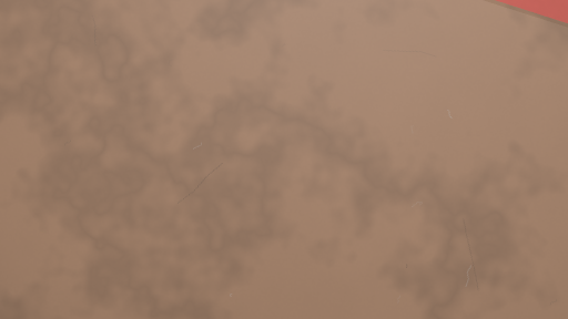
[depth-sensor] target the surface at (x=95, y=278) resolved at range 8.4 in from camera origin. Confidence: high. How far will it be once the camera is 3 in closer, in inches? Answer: It works out to 5.4 in.
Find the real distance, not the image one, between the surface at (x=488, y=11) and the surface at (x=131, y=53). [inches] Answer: I get 5.6 in.
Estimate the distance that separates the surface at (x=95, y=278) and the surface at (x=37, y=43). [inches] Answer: I get 3.8 in.
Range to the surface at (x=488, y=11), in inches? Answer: The depth is 8.3 in.
